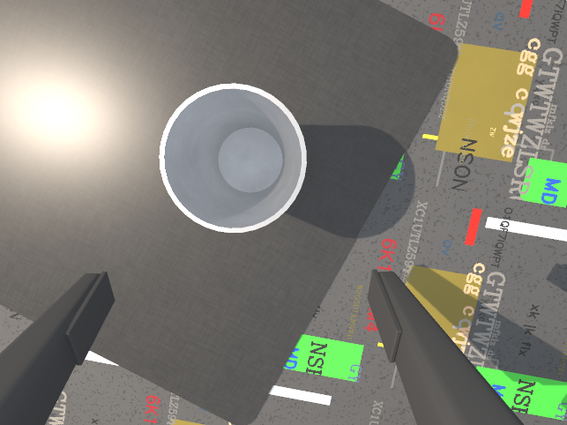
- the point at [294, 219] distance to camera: 12.8 inches
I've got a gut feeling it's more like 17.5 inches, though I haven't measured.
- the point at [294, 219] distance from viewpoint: 12.8 inches
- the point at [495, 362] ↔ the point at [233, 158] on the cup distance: 12.1 inches
